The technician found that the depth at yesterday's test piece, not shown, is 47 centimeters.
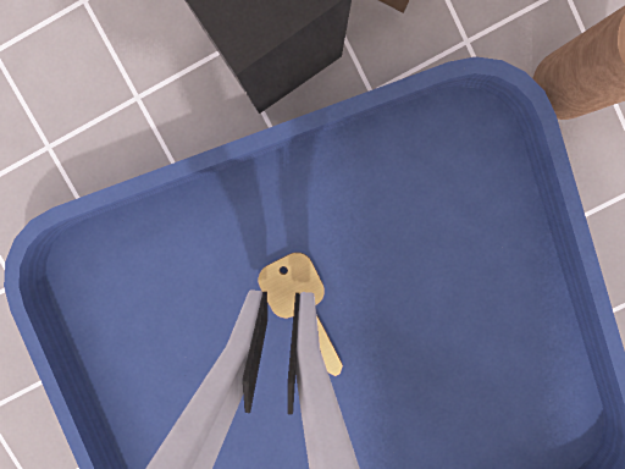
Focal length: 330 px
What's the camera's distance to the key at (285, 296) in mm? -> 150 millimetres
